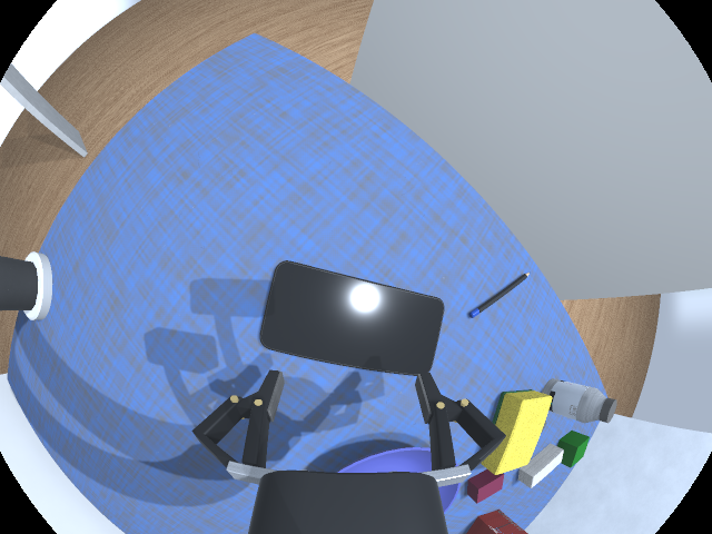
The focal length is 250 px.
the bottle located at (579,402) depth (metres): 0.186
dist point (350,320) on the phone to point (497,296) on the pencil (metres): 0.164
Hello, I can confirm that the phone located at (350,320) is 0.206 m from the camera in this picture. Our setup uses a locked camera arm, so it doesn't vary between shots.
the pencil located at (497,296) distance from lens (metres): 0.241
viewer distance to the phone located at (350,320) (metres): 0.206
